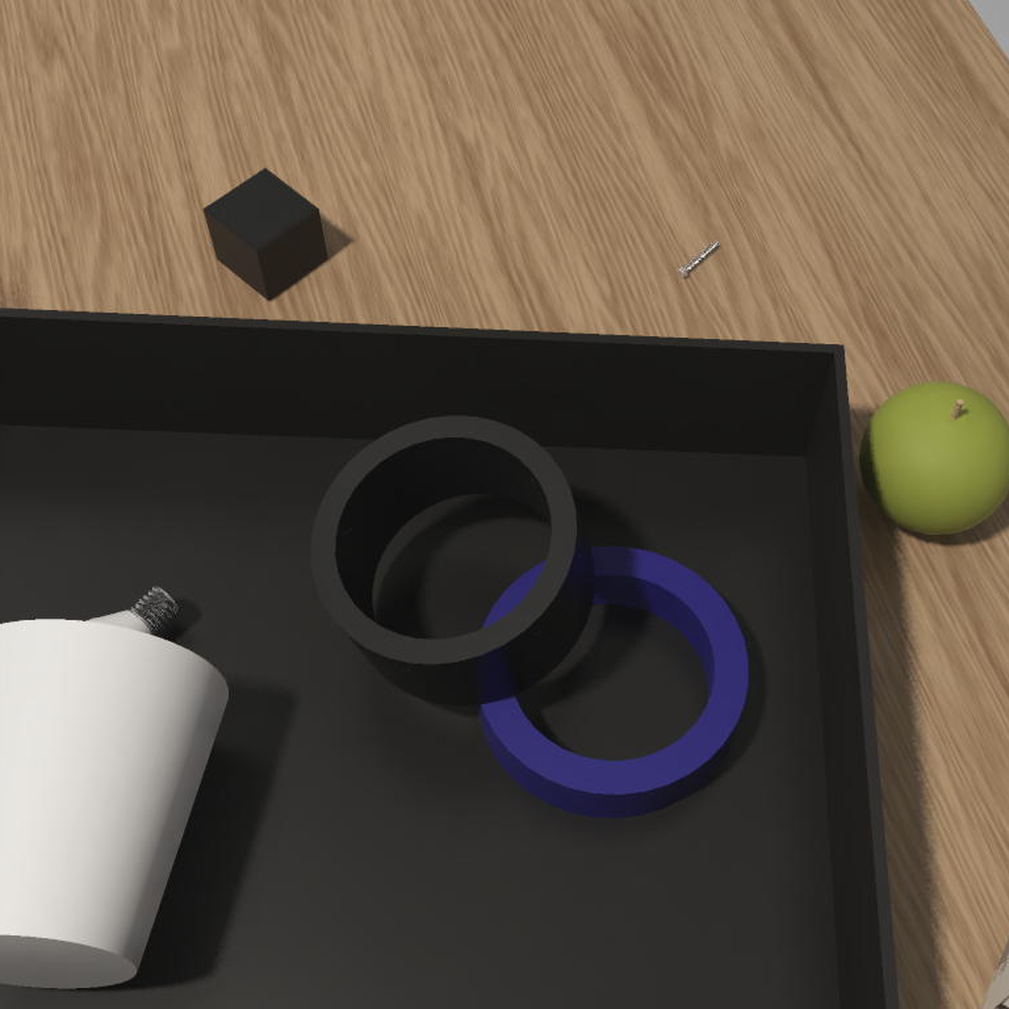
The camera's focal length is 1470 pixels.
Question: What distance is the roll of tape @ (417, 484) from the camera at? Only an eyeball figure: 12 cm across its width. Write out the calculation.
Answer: Physical size ~ 9.2 cm
Opposite edges: (356, 646), (561, 470)
Size in the image = sqrt((561 - 356)**2 + (646 - 470)**2) = 270 px
Depth = focal length * physical size / size in the image = 1470 * 9.2 / 270 = 50.1 cm
